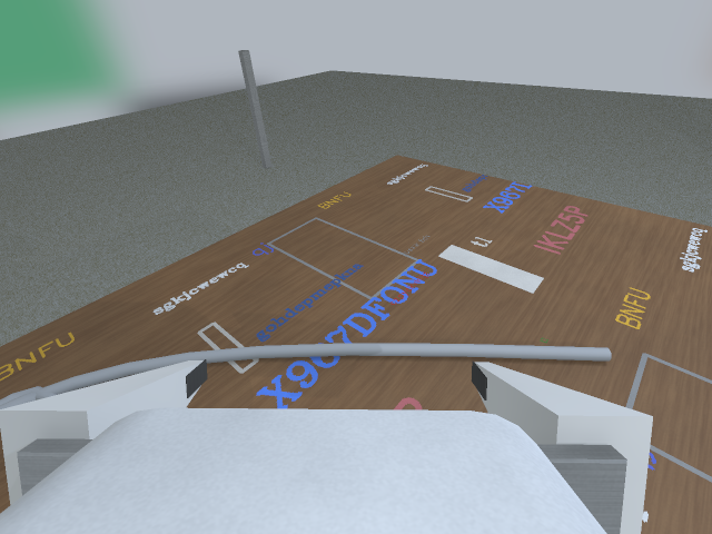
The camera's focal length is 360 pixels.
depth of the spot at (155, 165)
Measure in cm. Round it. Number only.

245

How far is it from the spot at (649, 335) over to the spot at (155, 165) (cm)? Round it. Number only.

283

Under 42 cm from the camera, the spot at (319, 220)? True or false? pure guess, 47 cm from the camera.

True.

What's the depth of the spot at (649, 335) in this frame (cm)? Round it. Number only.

20

